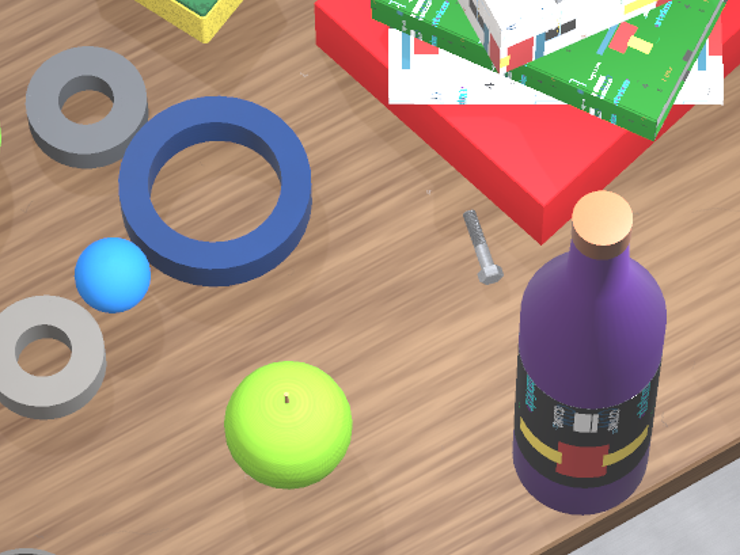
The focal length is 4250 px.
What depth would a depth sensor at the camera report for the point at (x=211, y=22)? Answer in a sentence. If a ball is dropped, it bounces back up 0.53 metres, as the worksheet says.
The distance between the lens and the point at (x=211, y=22) is 2.46 metres.
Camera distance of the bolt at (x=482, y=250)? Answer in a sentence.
The camera sees the bolt at (x=482, y=250) at a depth of 2.41 metres.
